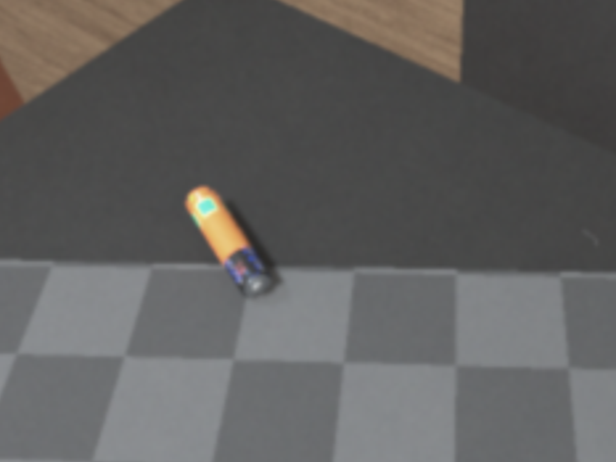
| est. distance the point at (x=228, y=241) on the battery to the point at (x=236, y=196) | 3cm. |
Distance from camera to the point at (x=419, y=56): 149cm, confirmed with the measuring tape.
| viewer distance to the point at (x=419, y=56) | 149cm. |
